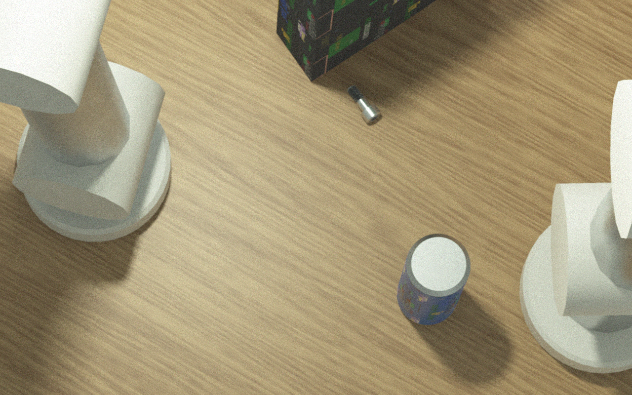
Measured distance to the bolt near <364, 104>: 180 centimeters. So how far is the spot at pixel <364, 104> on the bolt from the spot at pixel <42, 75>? 41 centimeters
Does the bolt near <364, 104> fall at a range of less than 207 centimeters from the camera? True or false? True
